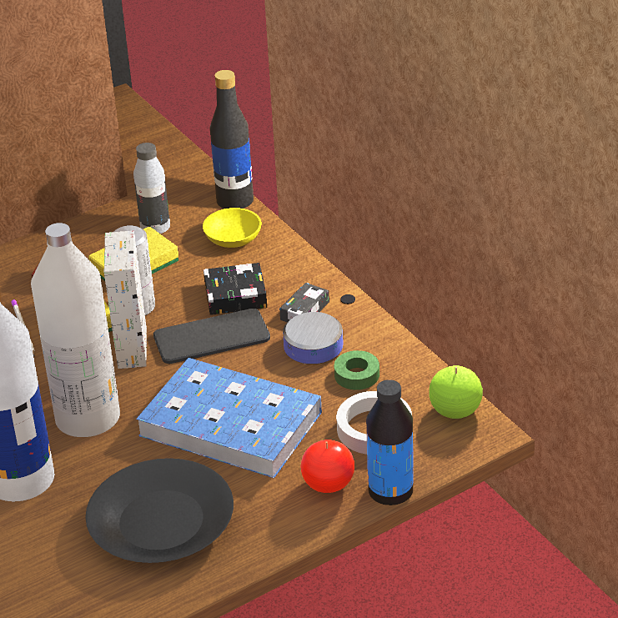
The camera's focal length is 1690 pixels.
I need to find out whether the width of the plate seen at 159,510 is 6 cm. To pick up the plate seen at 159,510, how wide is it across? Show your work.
Distance: about 213.7 cm
Opposite edges: (86, 522), (233, 498)
Size in the image = sqrt((233 - 86)^2 + (522 - 498)^2) = 149 px
Physical size = distance * size in the image / focal length = 213.7 * 149 / 1690 = 18.8 cm
